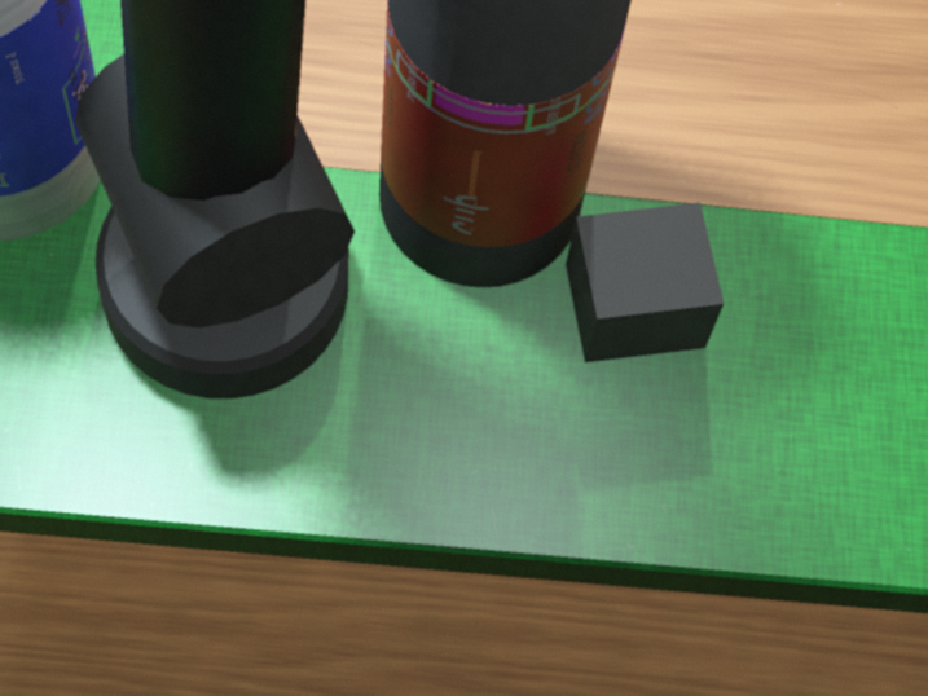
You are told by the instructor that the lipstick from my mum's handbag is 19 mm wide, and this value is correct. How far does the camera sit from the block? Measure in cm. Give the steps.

True span ≈ 5.9 cm
Opposite edges: (571, 290), (716, 273)
Apparent span = √((716 - 571)² + (290 - 273)²) = 146 px
Focal length ≈ 2030 px
Distance from the camera = focal length · true span / apparent span = 2030 · 5.9 / 146 = 82.0 cm
